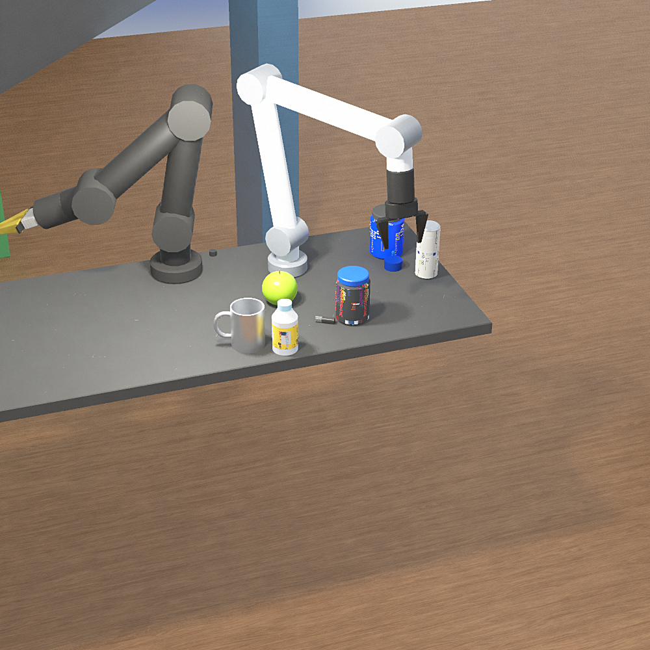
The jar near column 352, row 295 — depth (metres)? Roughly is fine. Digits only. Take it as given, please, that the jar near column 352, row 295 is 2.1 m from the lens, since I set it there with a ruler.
2.1
